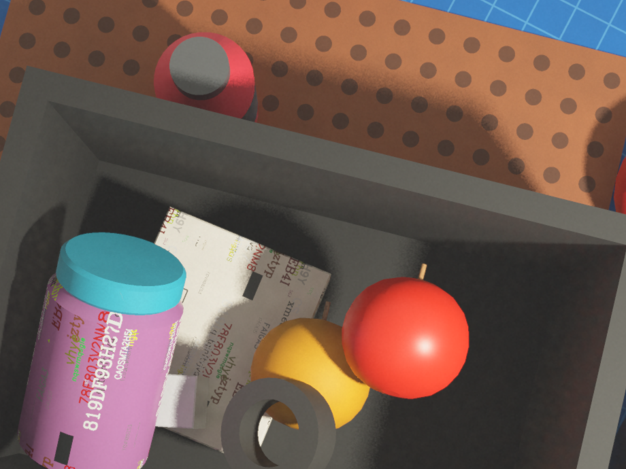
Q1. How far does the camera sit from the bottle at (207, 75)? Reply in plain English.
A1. The bottle at (207, 75) is at a depth of 27.5 in.

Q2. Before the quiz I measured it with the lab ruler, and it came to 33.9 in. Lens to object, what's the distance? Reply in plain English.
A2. In camera coordinates, the bottle at (207, 75) has a depth of 33.9 in.

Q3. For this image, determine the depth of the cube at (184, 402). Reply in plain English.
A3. The cube at (184, 402) sits 34 in from the camera.

